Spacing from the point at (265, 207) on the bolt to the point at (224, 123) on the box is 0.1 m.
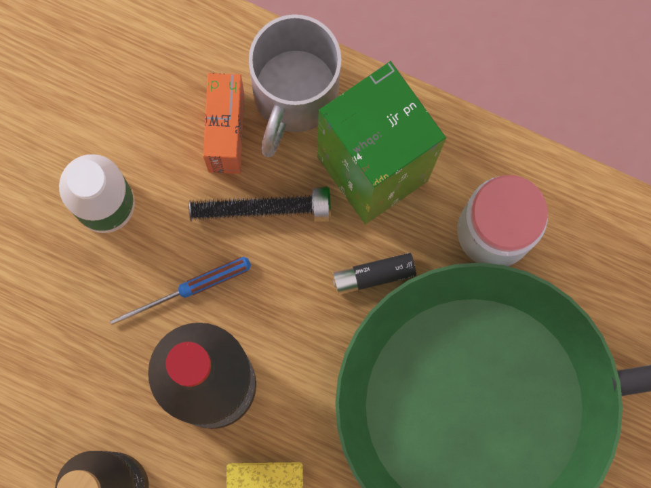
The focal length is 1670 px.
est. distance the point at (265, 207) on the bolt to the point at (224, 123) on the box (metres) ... 0.1
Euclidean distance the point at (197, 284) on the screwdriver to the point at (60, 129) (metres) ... 0.2
